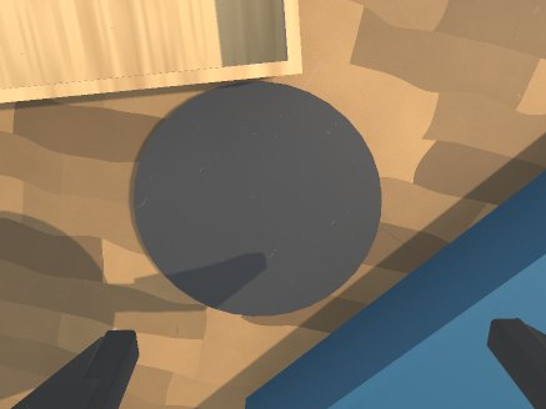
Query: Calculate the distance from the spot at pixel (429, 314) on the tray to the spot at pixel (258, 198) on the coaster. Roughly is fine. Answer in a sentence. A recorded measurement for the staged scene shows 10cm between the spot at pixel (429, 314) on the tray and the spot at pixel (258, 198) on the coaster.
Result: A straight line from the spot at pixel (429, 314) on the tray to the spot at pixel (258, 198) on the coaster would be 10cm long.
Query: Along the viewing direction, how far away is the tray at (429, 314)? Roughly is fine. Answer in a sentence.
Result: Measured from the camera, the tray at (429, 314) is 21cm away.
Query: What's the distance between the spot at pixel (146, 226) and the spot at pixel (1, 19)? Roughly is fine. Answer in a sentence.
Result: The Euclidean distance from the spot at pixel (146, 226) to the spot at pixel (1, 19) measures 12cm.
